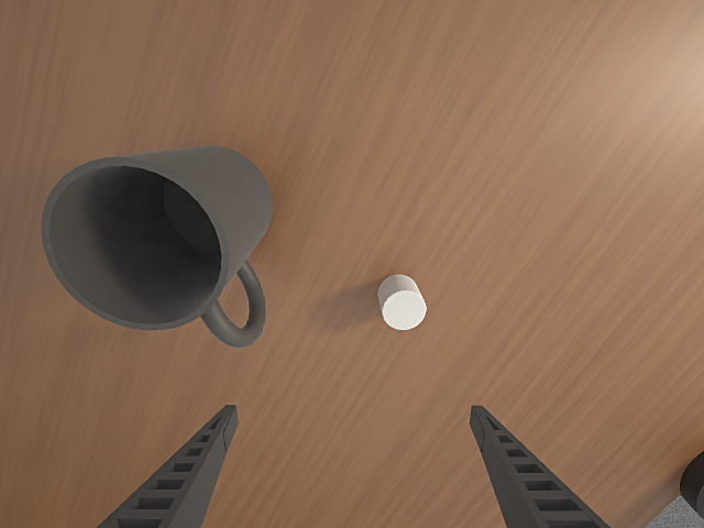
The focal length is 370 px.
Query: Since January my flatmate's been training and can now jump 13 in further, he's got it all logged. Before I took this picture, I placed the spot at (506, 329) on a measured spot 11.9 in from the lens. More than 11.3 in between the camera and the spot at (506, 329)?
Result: Yes
